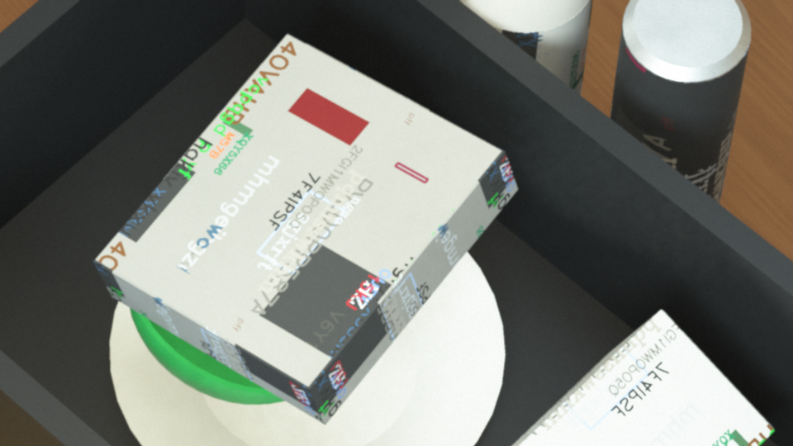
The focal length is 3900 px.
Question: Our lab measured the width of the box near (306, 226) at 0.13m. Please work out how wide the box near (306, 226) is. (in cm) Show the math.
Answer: Physical size ~ 13.0 cm (as stated)
No estimate is needed, so the answer is 13.0 cm.
